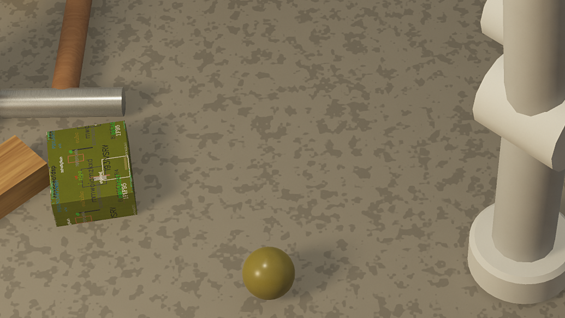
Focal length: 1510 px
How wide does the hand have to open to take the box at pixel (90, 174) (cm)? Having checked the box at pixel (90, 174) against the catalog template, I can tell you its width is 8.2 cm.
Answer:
8.2 cm
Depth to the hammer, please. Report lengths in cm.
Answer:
166.8 cm
